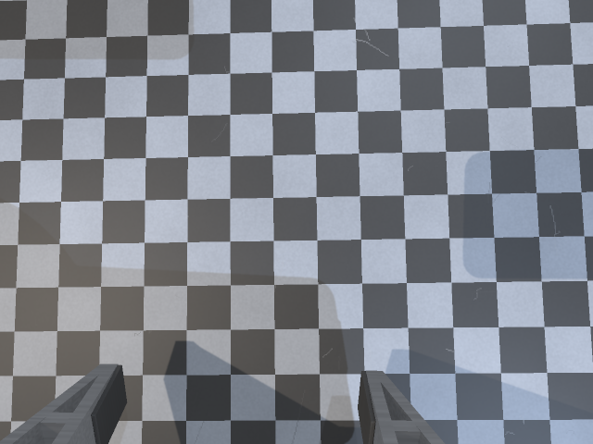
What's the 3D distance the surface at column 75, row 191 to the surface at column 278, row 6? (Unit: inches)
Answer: Around 3 inches
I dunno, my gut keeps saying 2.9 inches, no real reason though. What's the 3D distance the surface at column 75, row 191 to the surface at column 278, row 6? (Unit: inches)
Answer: Around 3 inches
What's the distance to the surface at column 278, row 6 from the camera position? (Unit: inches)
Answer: Around 5.1 inches
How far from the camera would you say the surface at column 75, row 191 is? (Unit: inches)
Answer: Around 5 inches
